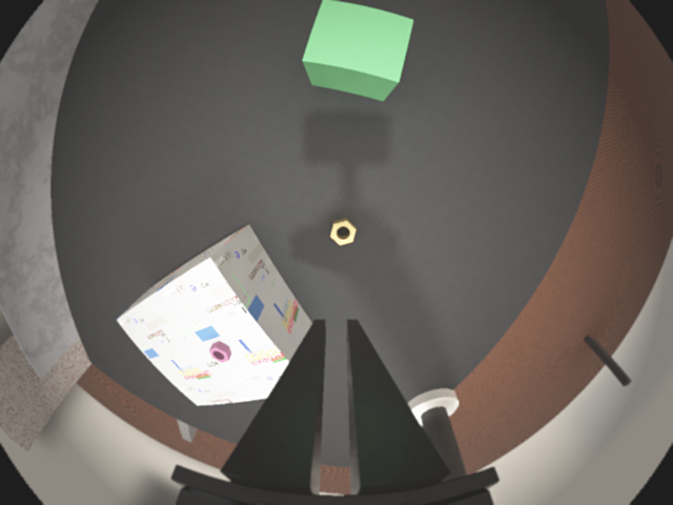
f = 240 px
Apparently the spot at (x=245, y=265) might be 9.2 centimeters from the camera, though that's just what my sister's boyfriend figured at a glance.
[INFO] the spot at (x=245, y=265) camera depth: 17.8 centimeters
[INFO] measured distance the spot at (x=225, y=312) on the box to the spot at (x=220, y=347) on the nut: 3.3 centimeters
